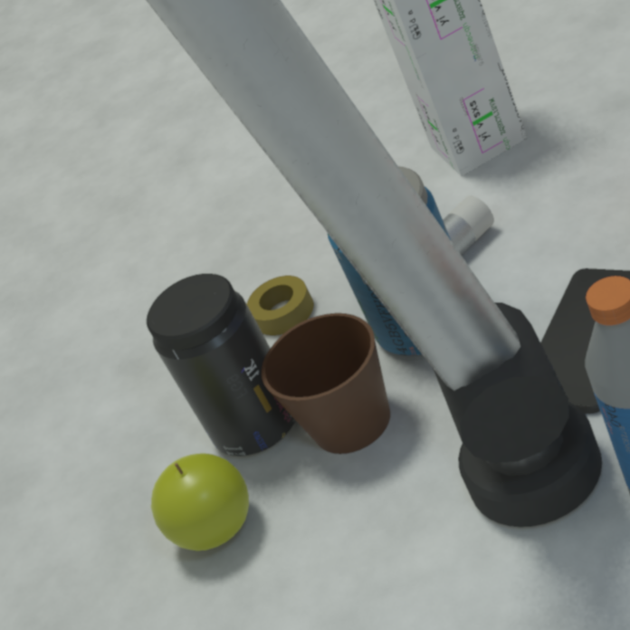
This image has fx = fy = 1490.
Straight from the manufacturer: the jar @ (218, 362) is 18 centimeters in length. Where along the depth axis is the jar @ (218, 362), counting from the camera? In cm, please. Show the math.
Real size = 18.0 cm, as given
Edges: (176, 281), (266, 448)
Size in the image = √((266 − 176)² + (448 − 281)²) = 190 px
Depth = focal length × real size ÷ size in the image = 1490 × 18.0 ÷ 190 = 141.2 cm
